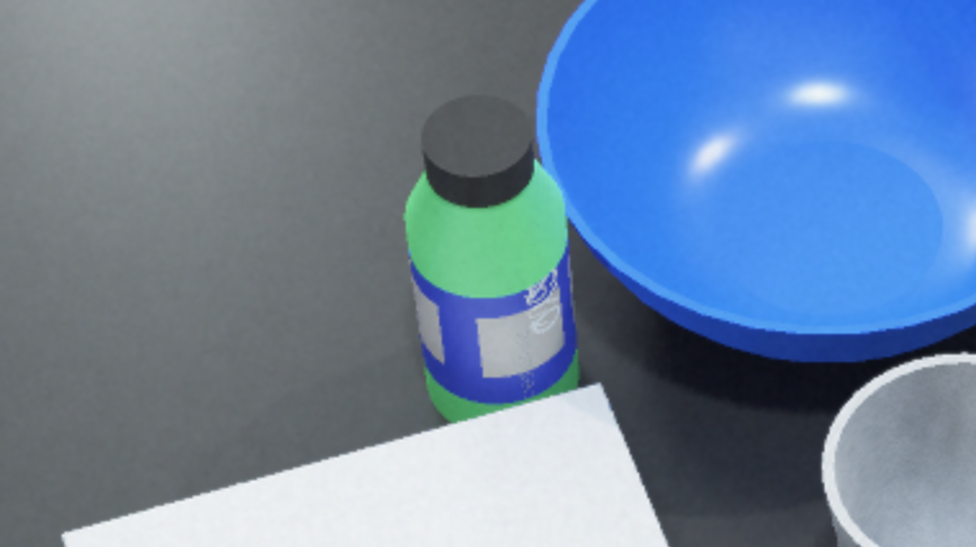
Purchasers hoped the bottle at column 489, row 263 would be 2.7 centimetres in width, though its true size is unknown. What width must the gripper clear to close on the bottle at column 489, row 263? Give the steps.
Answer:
Depth ≈ 108.9 cm
Edges: (412, 264), (566, 247)
Apparent span = sqrt((566 - 412)^2 + (264 - 247)^2) = 155 px
Focal length ≈ 3930 px
Actual span = depth * apparent span / focal length = 108.9 * 155 / 3930 = 4.3 cm
